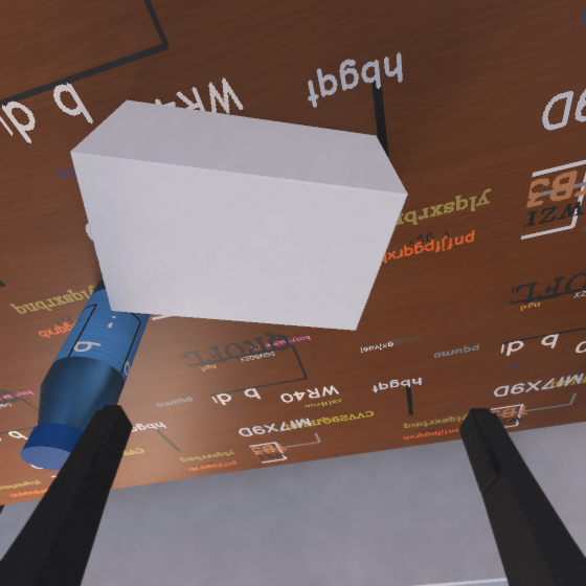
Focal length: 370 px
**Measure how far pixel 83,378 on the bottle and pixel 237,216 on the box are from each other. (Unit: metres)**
0.14

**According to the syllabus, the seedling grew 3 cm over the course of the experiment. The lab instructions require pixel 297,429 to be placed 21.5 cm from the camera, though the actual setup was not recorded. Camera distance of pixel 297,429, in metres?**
0.452

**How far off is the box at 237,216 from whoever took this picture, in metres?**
0.167

